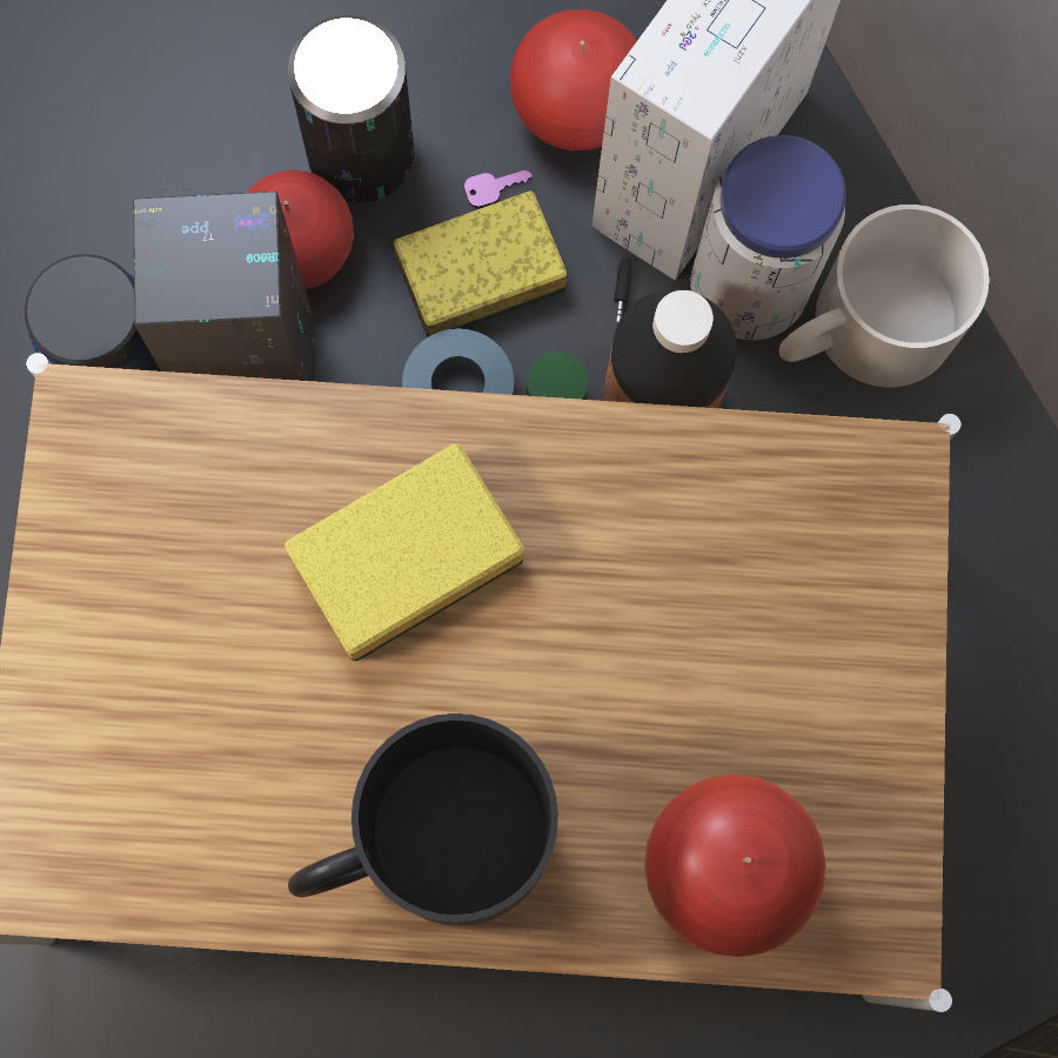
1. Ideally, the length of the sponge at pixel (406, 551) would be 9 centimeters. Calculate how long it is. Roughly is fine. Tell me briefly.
Somewhere around 10 centimeters.
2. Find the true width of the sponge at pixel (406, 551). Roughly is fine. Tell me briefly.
About 7 centimeters.
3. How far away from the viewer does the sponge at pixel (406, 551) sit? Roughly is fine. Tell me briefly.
Somewhere near 91 centimeters.
